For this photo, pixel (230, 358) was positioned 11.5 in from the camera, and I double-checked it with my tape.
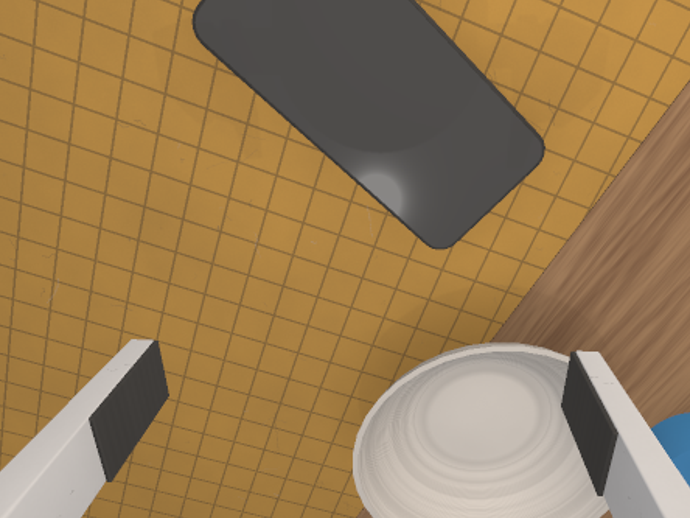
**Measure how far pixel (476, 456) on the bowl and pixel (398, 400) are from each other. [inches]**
2.8

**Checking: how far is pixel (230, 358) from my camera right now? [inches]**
11.5

